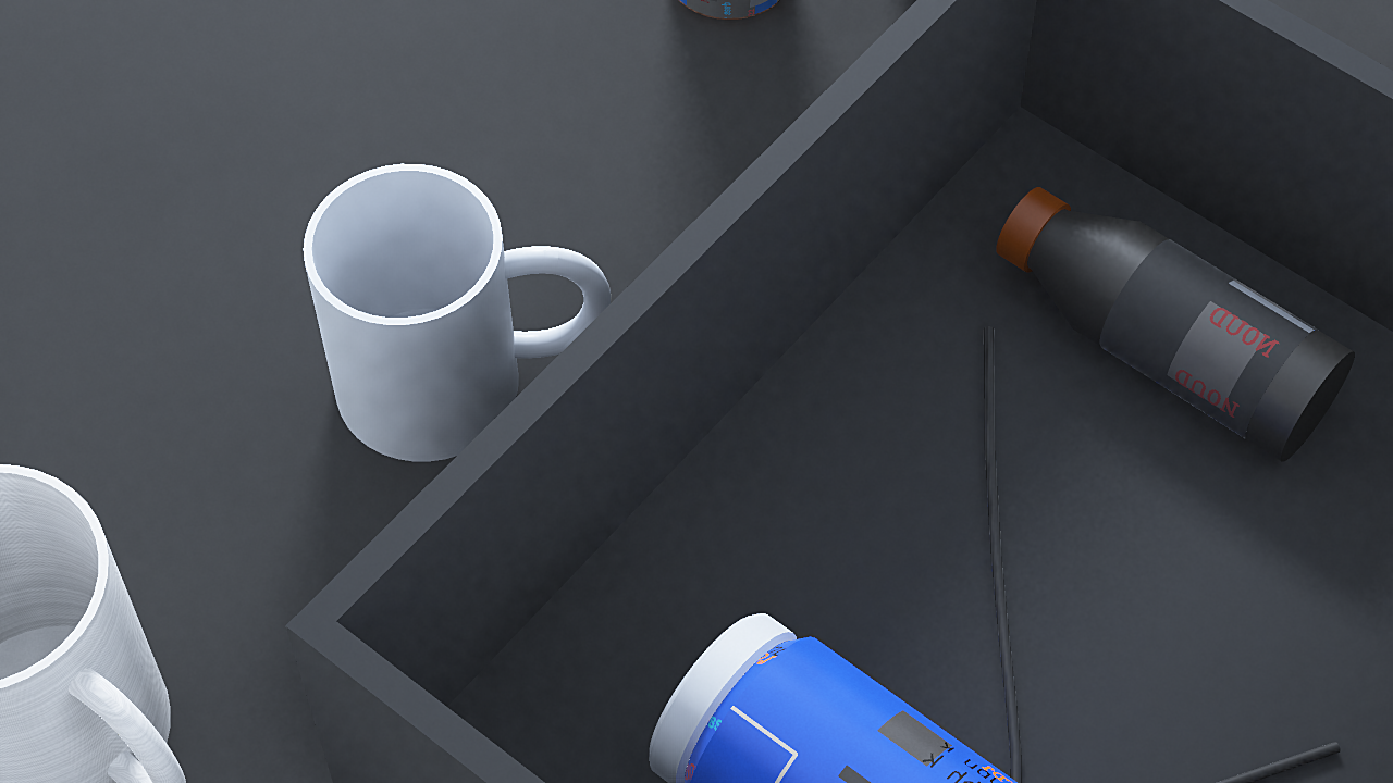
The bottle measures 4.6 cm across.
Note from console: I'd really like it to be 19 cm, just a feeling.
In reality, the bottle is 4.6 cm wide.
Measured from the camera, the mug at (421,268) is 97.8 cm away.
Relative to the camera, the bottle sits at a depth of 94.2 cm.
